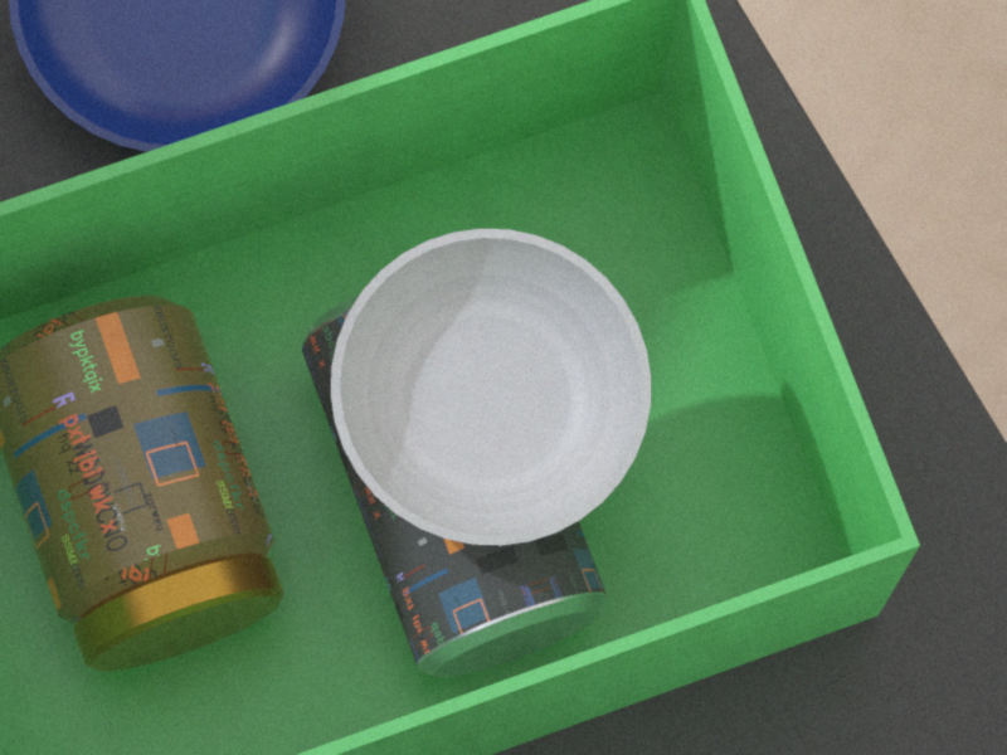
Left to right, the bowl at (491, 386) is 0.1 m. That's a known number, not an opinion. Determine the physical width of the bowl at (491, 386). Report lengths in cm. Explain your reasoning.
Actual span = 10.0 cm (given)
Answer: 10.0 cm
